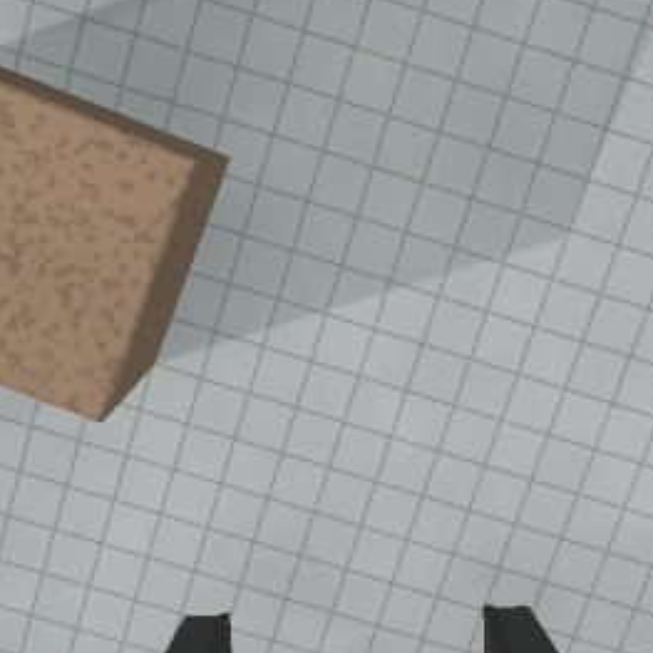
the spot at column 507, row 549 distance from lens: 10 inches.
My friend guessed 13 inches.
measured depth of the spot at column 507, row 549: 10 inches.
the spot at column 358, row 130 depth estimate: 9 inches.
